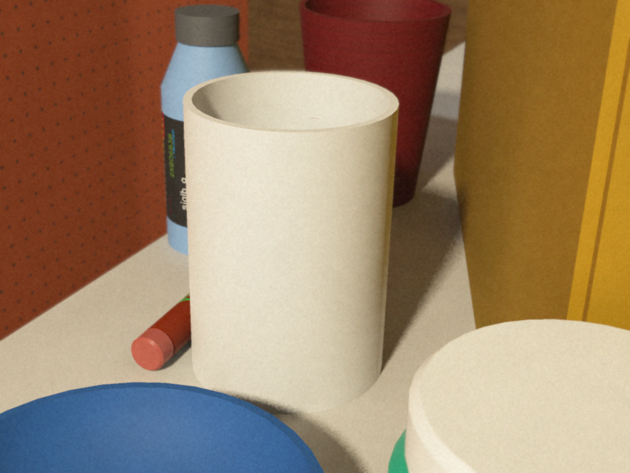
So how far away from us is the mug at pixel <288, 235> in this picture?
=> 31 cm
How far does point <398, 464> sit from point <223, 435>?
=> 12 cm
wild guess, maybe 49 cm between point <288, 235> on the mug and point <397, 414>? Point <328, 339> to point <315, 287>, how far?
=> 2 cm
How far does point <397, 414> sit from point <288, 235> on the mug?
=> 8 cm
